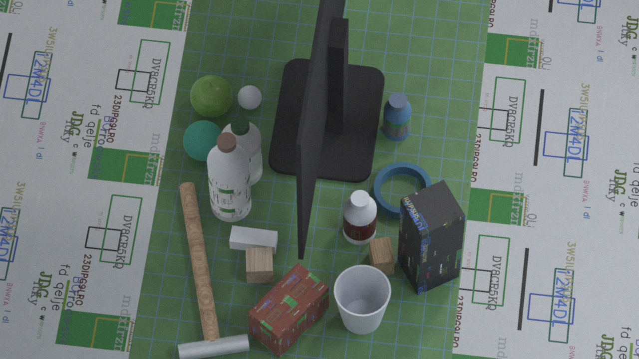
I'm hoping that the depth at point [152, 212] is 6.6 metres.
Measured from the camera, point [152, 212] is 5.1 metres away.
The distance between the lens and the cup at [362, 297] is 4 metres.
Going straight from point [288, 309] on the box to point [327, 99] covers 0.4 metres.
